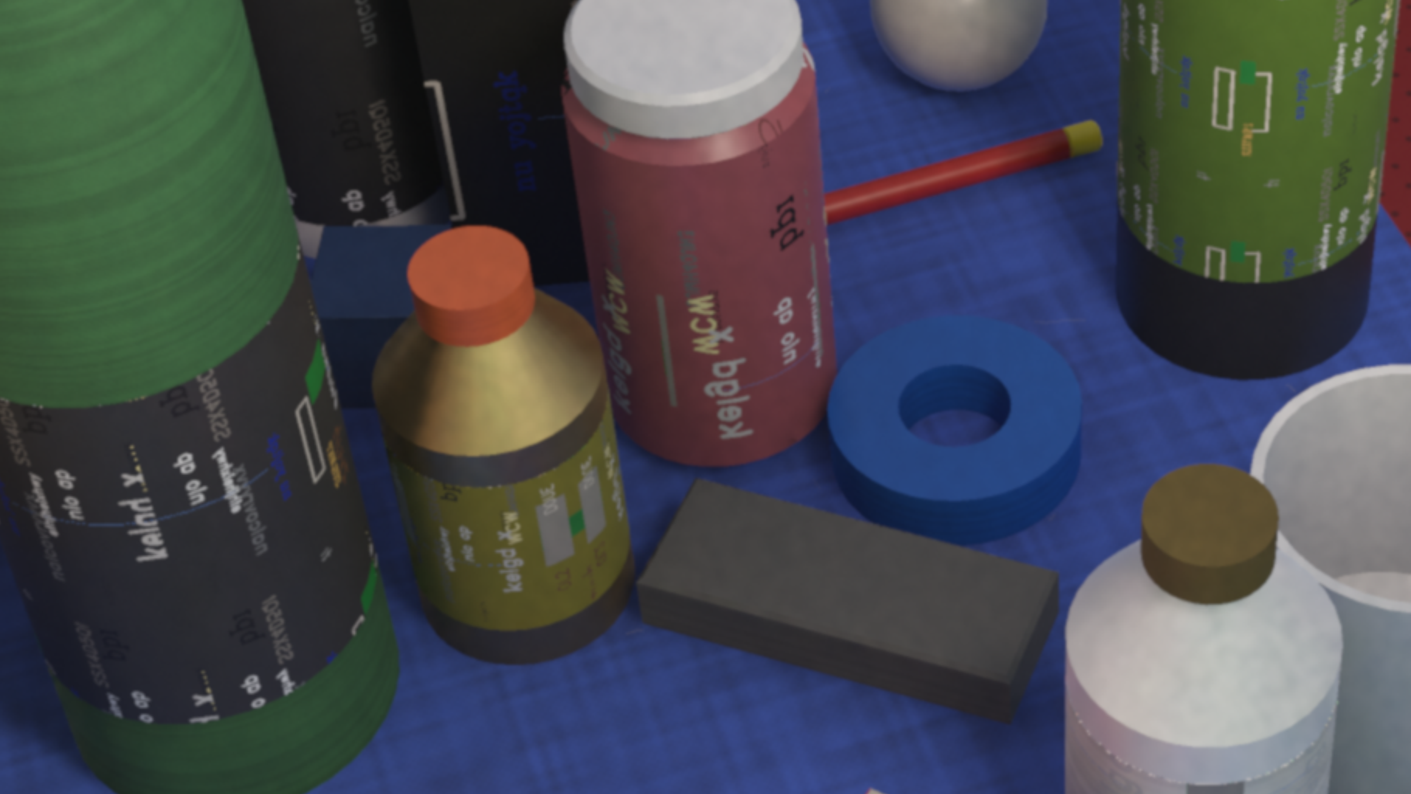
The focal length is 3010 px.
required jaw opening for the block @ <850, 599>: 4.3 centimetres
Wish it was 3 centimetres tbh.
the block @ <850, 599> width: 4.3 centimetres
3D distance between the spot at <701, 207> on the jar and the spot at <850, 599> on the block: 11.2 centimetres
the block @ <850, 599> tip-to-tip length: 10.8 centimetres
